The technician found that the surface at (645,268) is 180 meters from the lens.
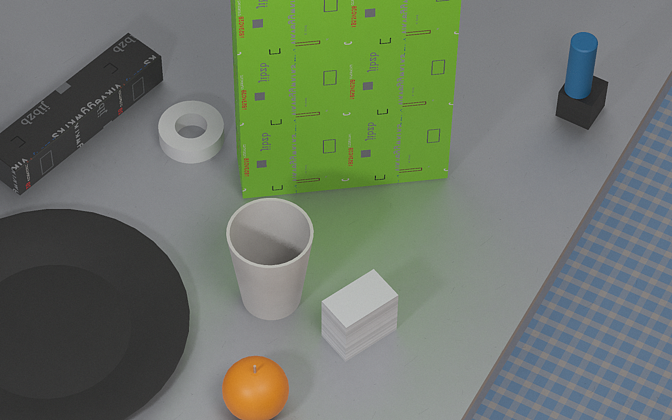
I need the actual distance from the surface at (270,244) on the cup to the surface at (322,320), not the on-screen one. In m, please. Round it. 0.1 meters
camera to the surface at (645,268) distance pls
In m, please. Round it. That 180 meters doesn't fit this picture. I'd estimate 3 meters.
